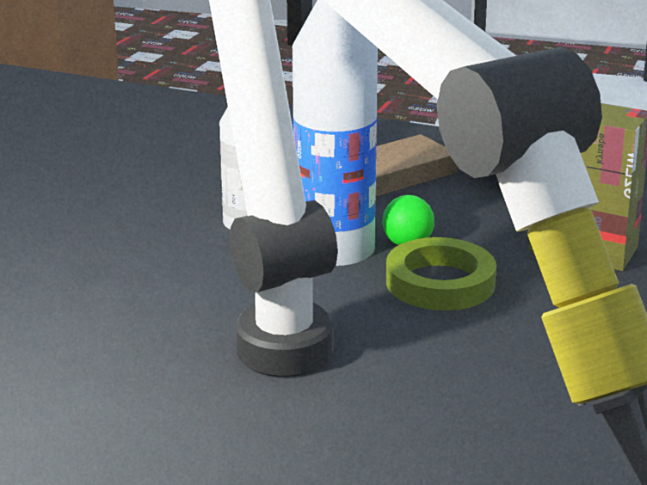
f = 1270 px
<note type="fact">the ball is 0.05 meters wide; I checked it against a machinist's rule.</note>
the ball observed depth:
1.27 meters
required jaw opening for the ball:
0.05 meters
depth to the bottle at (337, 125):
1.21 meters
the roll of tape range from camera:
1.17 meters
